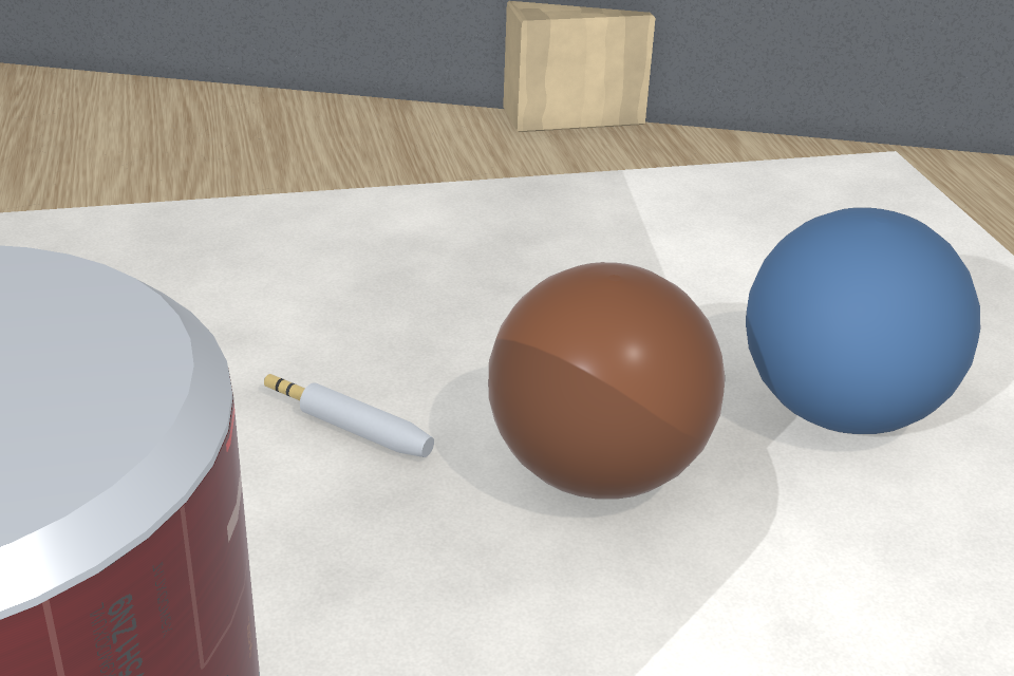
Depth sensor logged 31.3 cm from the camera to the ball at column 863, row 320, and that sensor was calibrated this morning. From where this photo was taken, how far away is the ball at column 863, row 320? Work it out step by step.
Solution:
Distance from the camera ≈ 31.3 cm (your figure)
So the depth is 31.3 cm.
